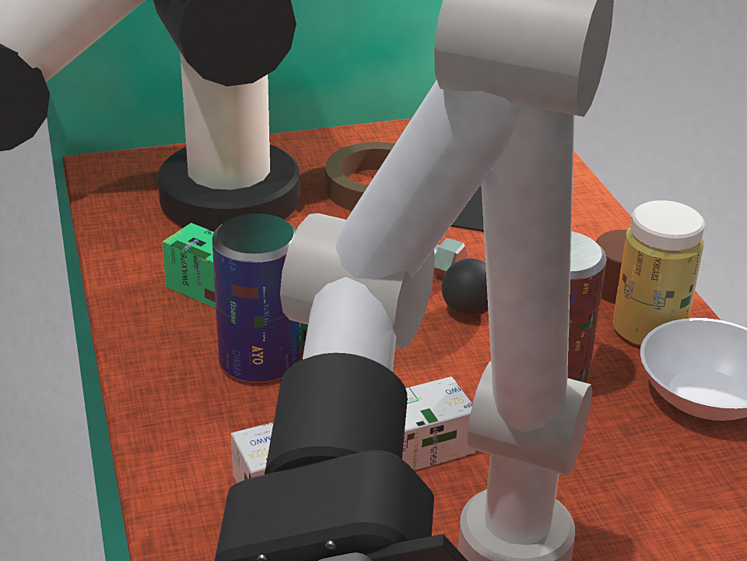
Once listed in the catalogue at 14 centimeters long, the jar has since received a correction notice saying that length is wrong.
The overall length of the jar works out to 10.8 centimeters.
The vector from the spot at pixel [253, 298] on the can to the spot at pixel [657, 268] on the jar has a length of 32.1 centimeters.
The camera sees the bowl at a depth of 103.3 centimeters.
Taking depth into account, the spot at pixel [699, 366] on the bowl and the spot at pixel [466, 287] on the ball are 19.9 centimeters apart.
